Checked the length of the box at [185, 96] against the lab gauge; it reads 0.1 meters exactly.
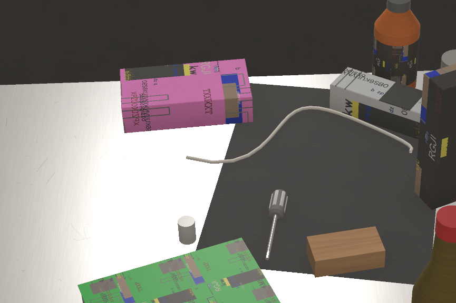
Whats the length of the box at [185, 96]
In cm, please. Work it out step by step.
Real size: about 10.0 cm, as given
So the length is 10.0 cm.
